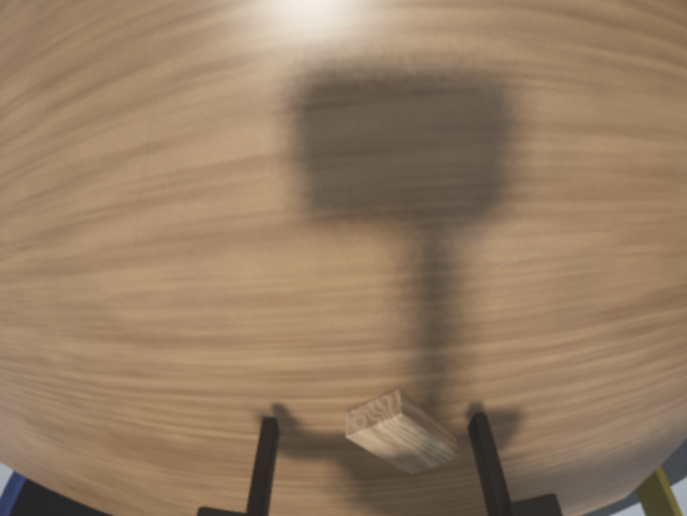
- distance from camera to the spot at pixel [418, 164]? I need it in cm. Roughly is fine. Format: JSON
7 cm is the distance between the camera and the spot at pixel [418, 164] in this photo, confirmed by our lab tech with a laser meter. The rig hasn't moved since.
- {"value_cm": 7}
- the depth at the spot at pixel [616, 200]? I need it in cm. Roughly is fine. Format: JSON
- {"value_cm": 7}
